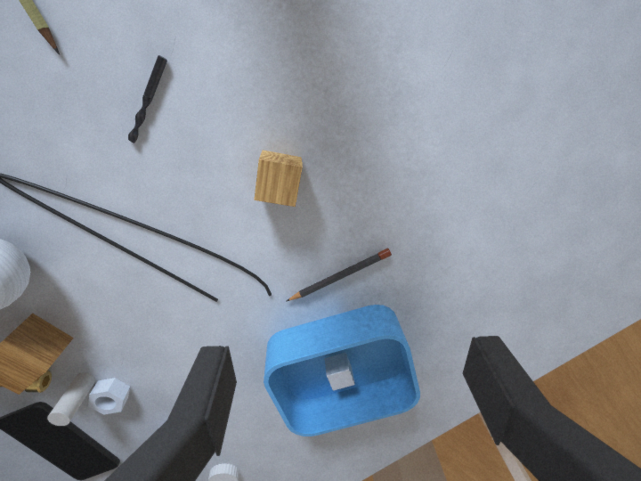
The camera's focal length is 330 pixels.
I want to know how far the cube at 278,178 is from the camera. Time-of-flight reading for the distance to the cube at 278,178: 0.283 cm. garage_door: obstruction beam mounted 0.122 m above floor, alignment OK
It looks closer to 0.283 m, so I'd double-check that 0.283 cm.
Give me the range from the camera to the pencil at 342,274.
0.365 m
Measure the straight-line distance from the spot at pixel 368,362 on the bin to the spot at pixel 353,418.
0.069 m
